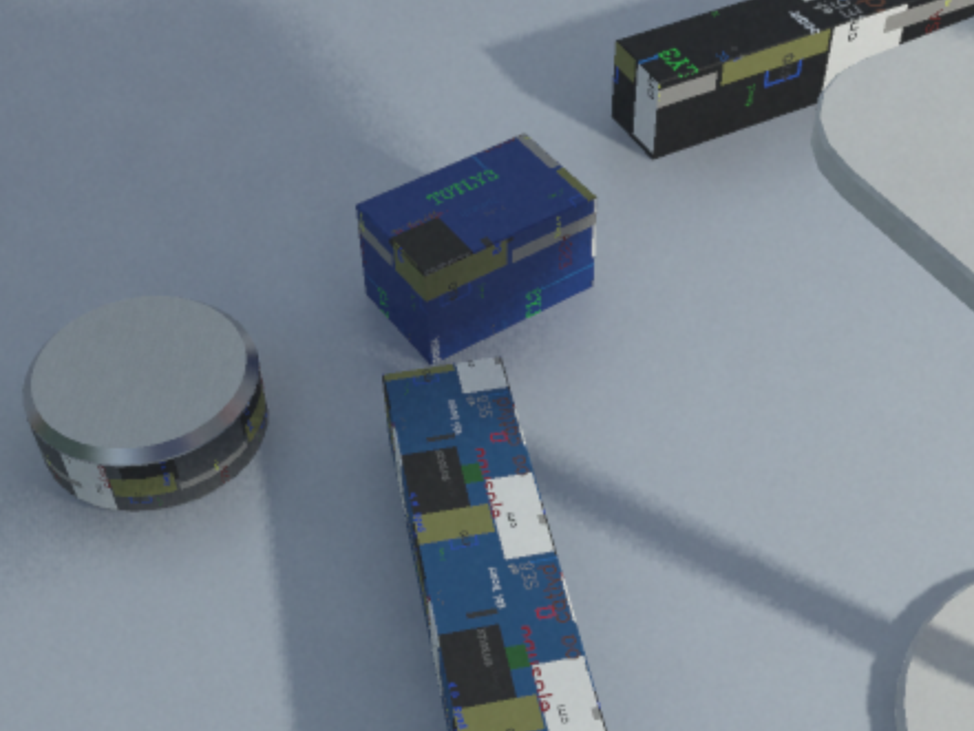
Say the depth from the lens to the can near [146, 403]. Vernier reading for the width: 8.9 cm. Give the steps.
Actual span = 8.9 cm (given)
Edge pixels: (34, 436), (259, 371)
Span in the image = sqrt((259 - 34)**2 + (436 - 371)**2) = 234 px
Focal length ~ 1420 px
Distance = focal length * actual span / span in the image = 1420 * 8.9 / 234 = 54.0 cm
